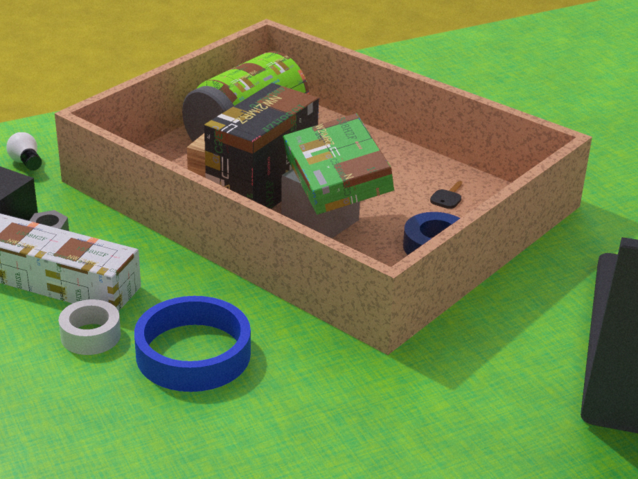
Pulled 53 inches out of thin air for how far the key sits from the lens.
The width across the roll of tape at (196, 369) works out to 3.5 inches.
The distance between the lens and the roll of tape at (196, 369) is 35.6 inches.
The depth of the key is 44.8 inches.
